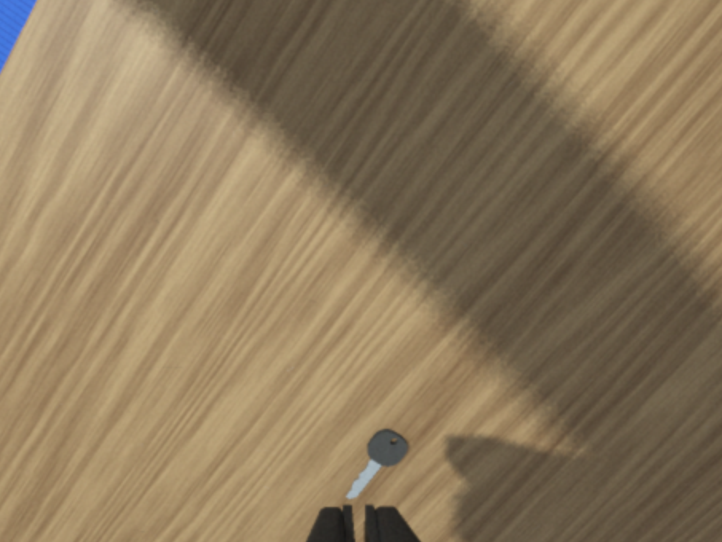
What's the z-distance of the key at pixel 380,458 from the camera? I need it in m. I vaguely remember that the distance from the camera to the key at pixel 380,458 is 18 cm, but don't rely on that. 0.26m
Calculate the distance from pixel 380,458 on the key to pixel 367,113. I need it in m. 0.175m
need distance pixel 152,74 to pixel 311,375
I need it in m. 0.158m
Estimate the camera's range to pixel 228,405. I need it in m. 0.251m
